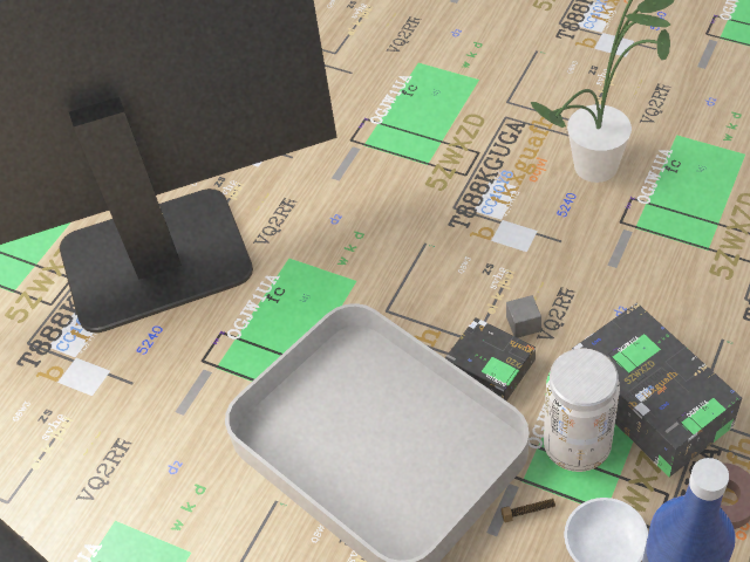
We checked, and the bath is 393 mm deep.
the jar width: 74 mm.
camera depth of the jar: 1167 mm.
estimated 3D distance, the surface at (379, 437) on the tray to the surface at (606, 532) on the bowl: 276 mm.
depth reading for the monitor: 1301 mm.
